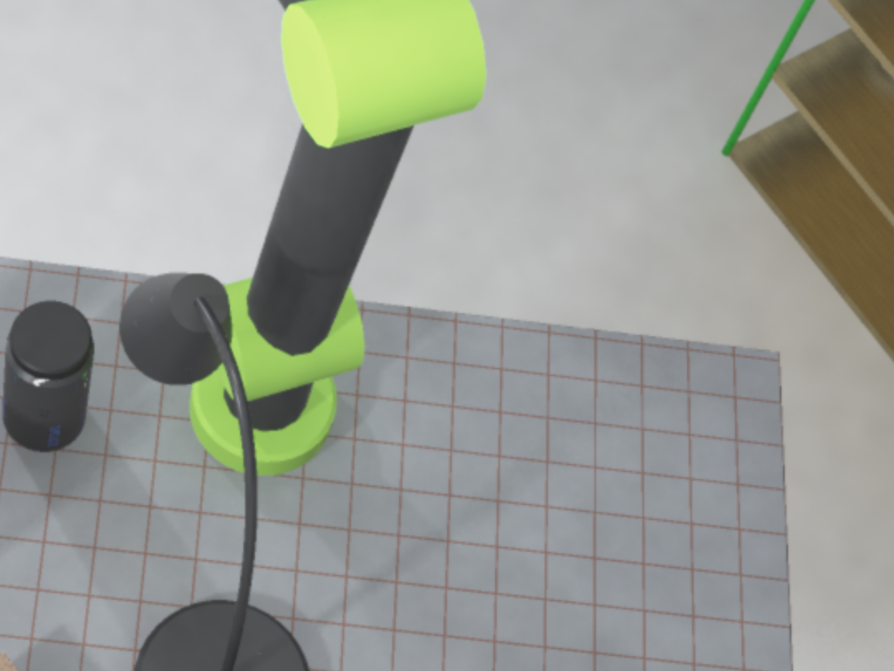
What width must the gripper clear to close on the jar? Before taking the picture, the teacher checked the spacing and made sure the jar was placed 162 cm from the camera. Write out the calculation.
Distance from the camera = 162.0 cm (as stated)
Edges: (5, 374), (90, 379)
Apparent span = √((90 − 5)² + (379 − 374)²) = 85 px
Focal length ≈ 2370 px
Real span = distance from the camera × apparent span ÷ focal length = 162.0 × 85 ÷ 2370 = 5.8 cm
